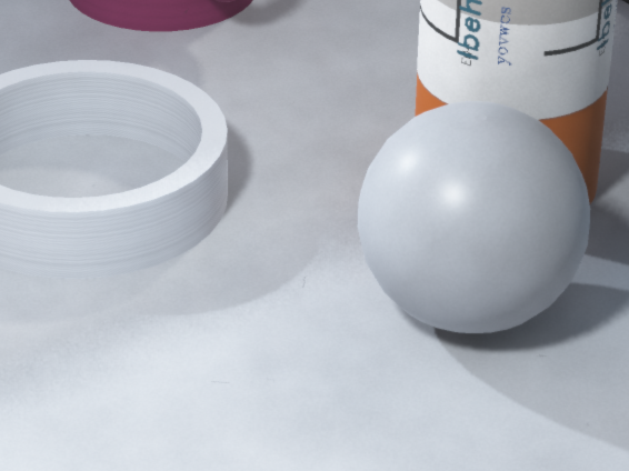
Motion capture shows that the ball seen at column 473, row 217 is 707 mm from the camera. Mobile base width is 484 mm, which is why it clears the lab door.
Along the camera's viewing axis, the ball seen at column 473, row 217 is 707 mm out.
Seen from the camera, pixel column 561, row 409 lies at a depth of 724 mm.
